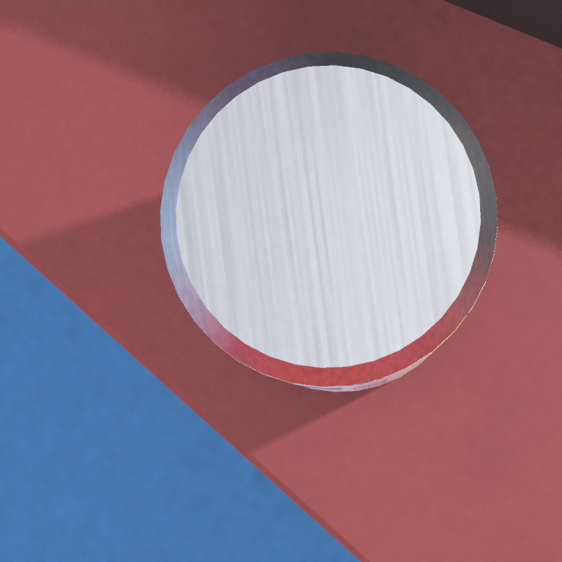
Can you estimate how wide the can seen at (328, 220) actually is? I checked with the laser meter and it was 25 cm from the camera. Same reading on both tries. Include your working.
Depth = 25.0 cm (as stated)
Endpoints: (180, 141), (477, 297)
Span in the image = √((477 - 180)² + (297 - 141)²) = 335 px
Focal length ≈ 1400 px
True span = depth · span in the image / focal length = 25.0 · 335 / 1400 = 6.0 cm
